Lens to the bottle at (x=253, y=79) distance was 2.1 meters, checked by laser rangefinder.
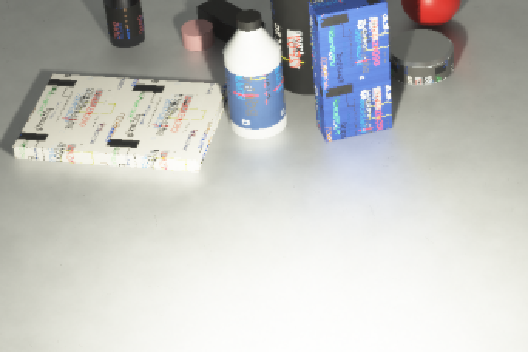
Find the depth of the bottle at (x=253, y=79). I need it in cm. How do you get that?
Depth = 210.0 cm (your figure)
There's nothing to calculate: the depth is 210.0 cm.
